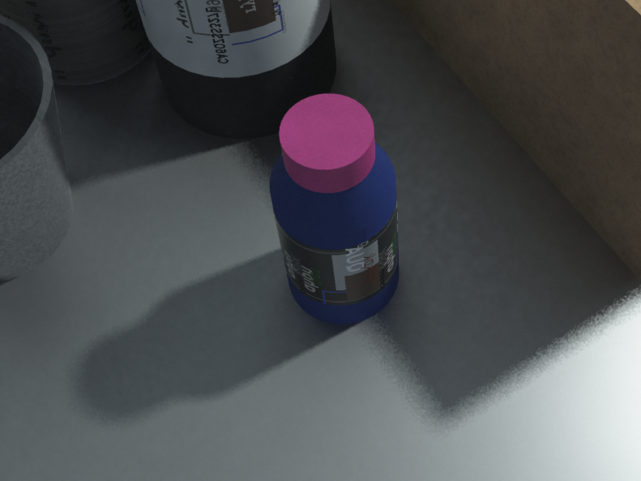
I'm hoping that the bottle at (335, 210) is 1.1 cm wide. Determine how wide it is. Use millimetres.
Approximately 41 millimeters.
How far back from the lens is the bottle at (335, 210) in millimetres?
Somewhere near 363 millimeters.
